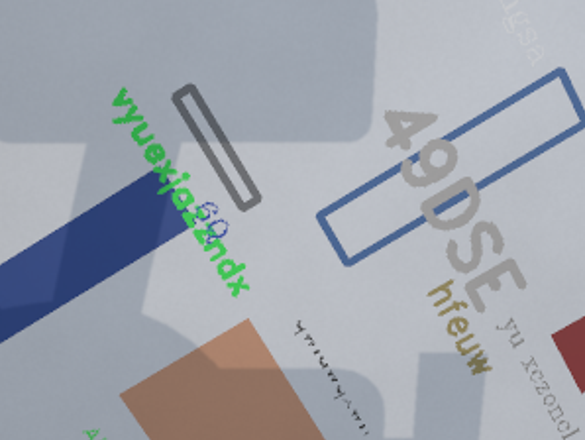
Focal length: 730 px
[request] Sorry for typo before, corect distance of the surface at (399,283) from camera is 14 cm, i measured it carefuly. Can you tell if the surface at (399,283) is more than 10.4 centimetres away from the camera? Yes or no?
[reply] Yes
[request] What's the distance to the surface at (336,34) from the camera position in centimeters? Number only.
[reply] 13.1
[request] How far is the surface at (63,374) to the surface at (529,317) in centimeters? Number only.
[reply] 9
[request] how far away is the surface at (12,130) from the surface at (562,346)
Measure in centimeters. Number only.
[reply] 11.1
